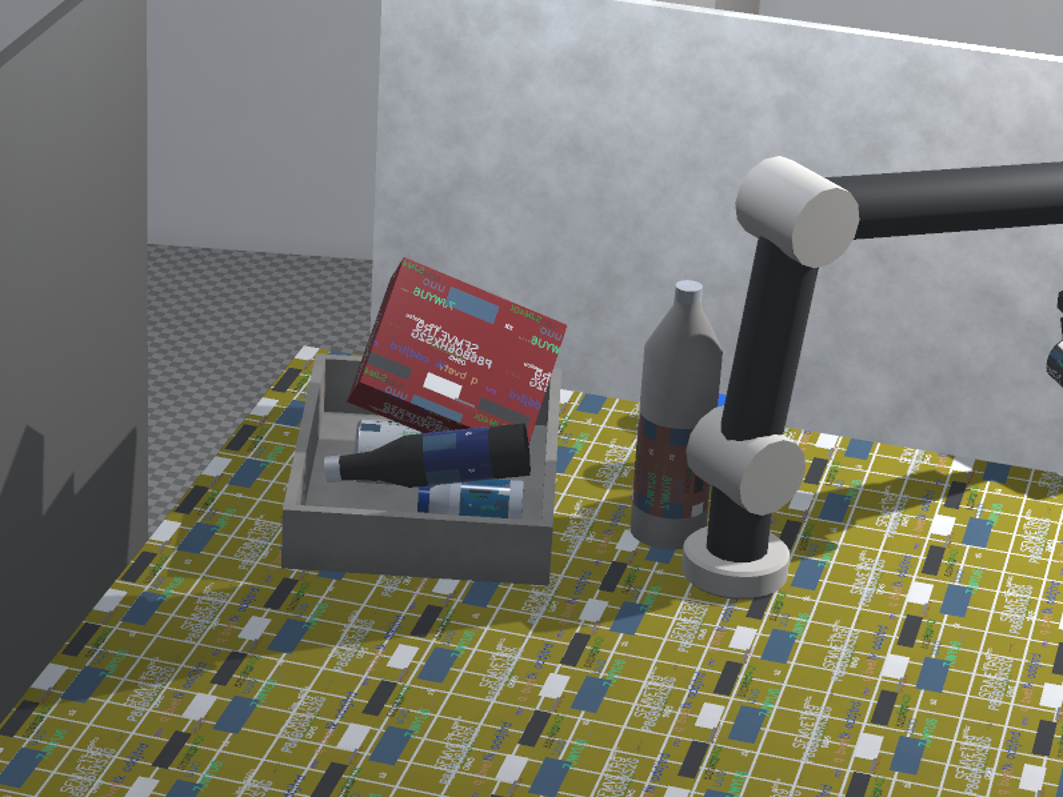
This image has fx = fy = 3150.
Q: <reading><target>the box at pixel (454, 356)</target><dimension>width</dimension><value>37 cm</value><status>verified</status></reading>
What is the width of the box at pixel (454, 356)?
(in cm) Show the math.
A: Real span = 37.0 cm, as given
So the width is 37.0 cm.
